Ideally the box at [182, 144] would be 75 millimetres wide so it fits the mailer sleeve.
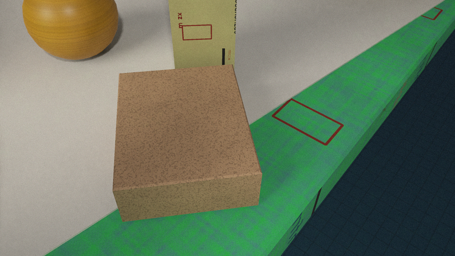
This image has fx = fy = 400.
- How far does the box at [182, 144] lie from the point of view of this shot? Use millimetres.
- 190 millimetres
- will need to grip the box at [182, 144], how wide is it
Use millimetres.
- 65 millimetres
